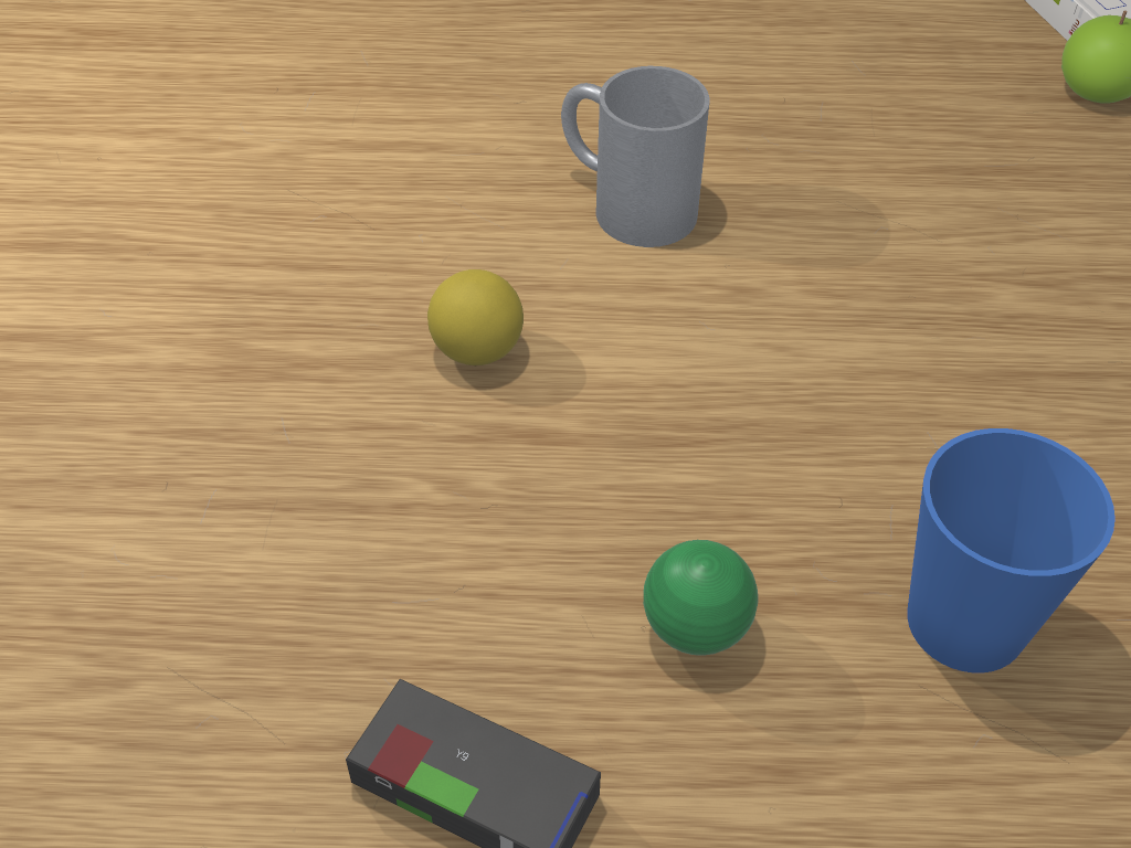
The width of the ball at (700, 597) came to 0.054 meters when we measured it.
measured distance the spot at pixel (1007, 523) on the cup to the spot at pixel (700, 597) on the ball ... 0.164 meters.
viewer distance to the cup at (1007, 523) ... 0.671 meters.
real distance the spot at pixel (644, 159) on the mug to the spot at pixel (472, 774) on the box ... 0.398 meters.
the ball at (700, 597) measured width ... 0.054 meters.
